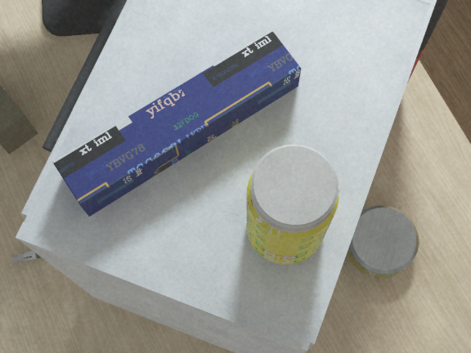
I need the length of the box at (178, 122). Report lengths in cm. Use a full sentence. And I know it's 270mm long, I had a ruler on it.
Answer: The span of the box at (178, 122) along its longest direction is 27 cm.
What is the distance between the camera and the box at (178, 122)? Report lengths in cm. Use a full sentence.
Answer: The depth of the box at (178, 122) is 75.3 cm.
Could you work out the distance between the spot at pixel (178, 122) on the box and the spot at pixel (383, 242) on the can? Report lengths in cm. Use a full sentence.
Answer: Measured in 3D, the distance from the spot at pixel (178, 122) on the box to the spot at pixel (383, 242) on the can is 50.9 cm.
